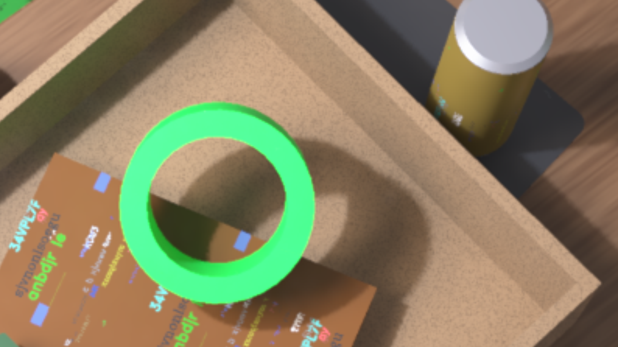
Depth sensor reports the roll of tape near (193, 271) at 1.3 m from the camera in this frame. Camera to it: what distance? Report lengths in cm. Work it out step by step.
Distance ≈ 130.0 cm (your figure)
No estimate is needed, so the answer is 130.0 cm.
